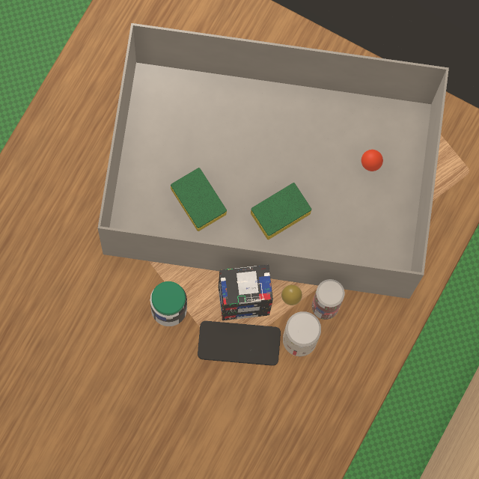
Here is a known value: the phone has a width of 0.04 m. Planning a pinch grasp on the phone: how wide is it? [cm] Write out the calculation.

Actual size: about 4.0 cm (as stated)
Answer: 4.0 cm
